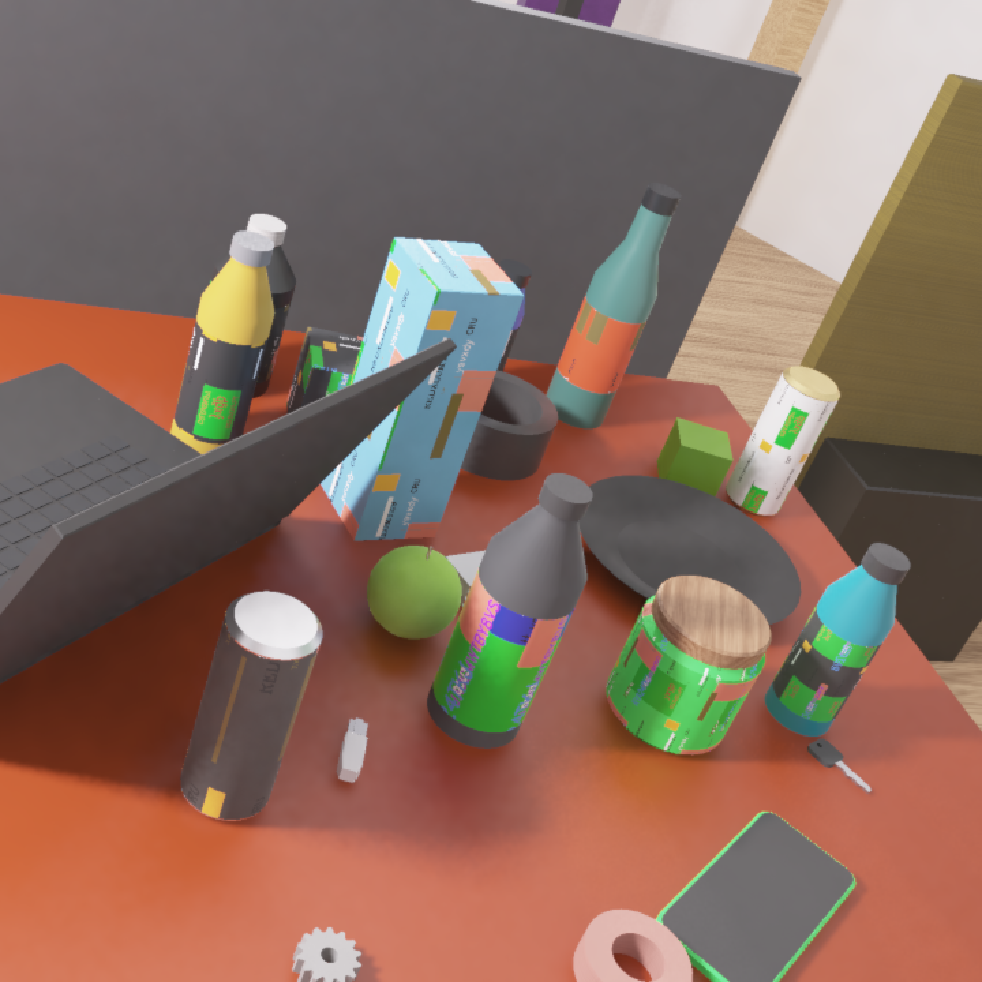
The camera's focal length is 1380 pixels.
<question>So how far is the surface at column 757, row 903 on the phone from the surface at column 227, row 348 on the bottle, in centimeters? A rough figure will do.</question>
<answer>53 cm</answer>
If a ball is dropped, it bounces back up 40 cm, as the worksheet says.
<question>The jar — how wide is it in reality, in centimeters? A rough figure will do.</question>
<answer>9 cm</answer>
